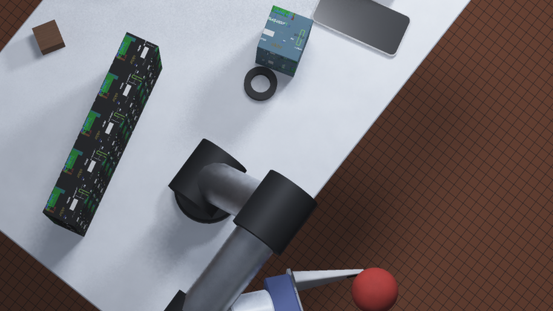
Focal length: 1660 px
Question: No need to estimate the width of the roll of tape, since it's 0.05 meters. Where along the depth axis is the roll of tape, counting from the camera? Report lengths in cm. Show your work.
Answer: Real size ≈ 5.0 cm (from the question)
Edges: (244, 83), (276, 83)
Size in pixels = 276 - 244 = 32 px
Depth = focal length * real size / size in pixels = 1660 * 5.0 / 32 = 259.4 cm
